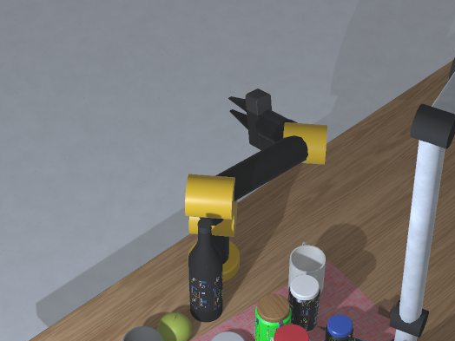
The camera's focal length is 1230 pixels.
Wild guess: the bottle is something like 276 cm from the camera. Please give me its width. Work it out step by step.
Depth ≈ 272.7 cm
Opposite edges: (188, 271), (221, 270)
Apparent size = √((221 - 188)² + (271 - 270)²) = 33 px
Physical size = depth × apparent size / focal length = 272.7 × 33 / 1230 = 7.3 cm
